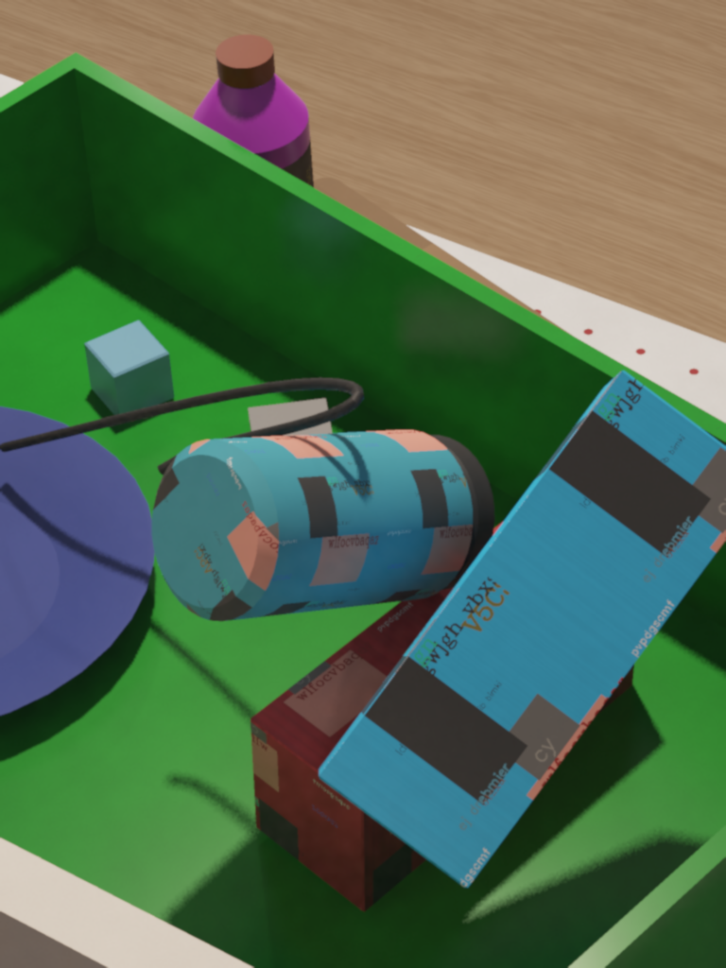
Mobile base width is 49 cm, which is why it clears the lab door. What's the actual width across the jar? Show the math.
Distance ~ 122.8 cm
Edges: (318, 434), (327, 609)
Size in the image = sqrt((327 - 318)**2 + (609 - 434)**2) = 175 px
Focal length ~ 2920 px
True size = distance * size in the image / focal length = 122.8 * 175 / 2920 = 7.4 cm
